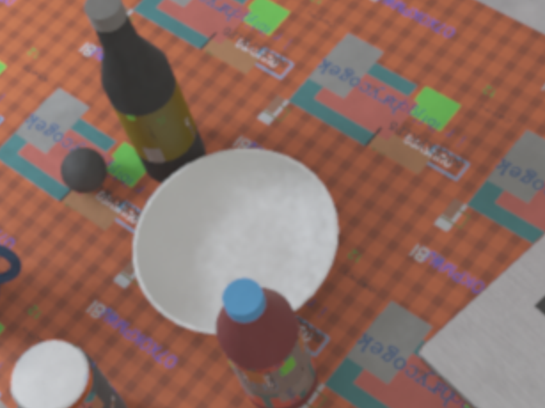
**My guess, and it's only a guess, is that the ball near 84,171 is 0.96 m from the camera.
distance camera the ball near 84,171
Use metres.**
1.206 m.

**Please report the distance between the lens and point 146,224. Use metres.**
1.172 m.

